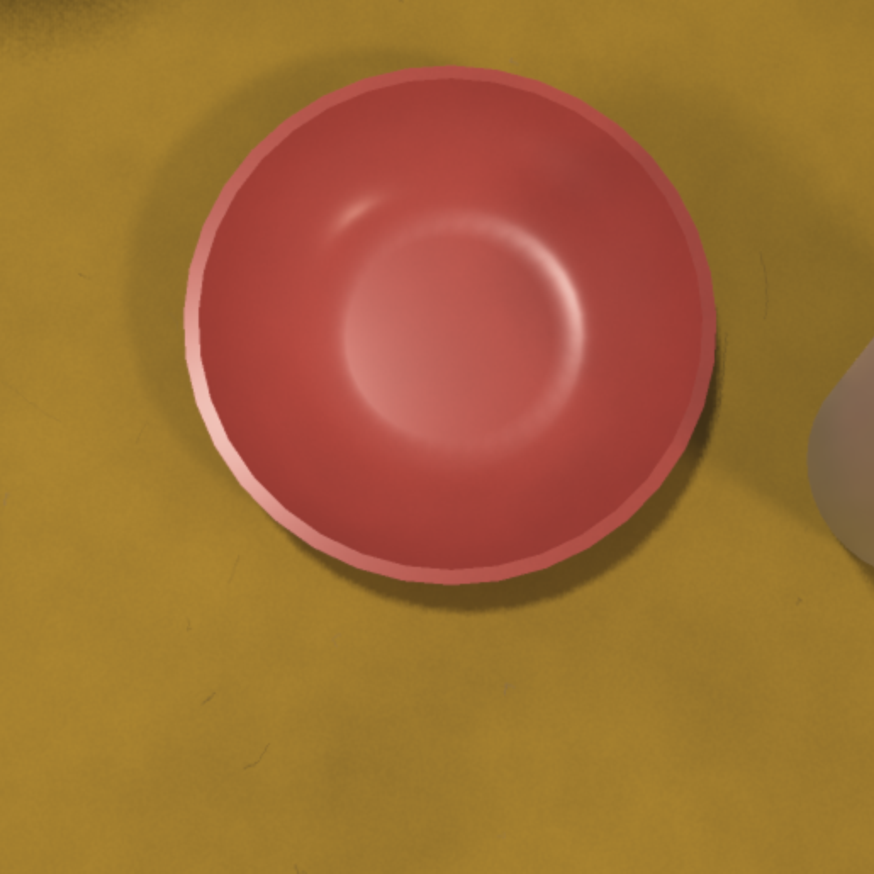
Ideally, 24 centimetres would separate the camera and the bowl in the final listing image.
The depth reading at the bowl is 32 centimetres.
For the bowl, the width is 11 centimetres.
